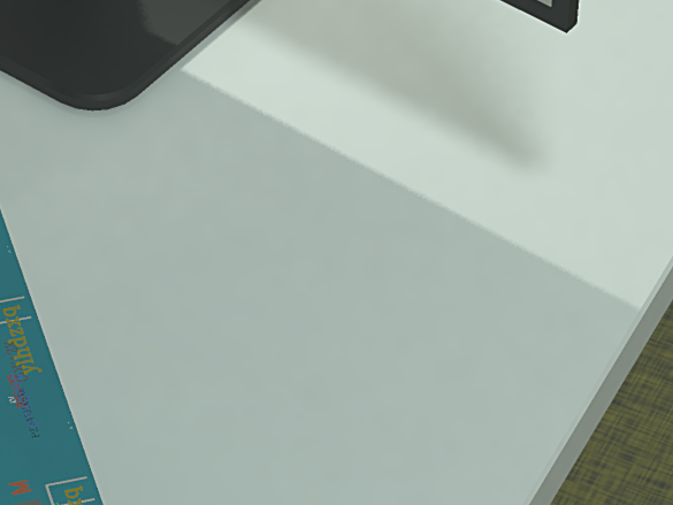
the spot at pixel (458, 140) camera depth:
2.02 m.
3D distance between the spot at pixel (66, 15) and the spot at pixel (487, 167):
0.22 m.
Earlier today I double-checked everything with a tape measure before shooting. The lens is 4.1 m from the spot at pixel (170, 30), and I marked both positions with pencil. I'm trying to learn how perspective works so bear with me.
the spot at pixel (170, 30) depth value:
4.1 m.
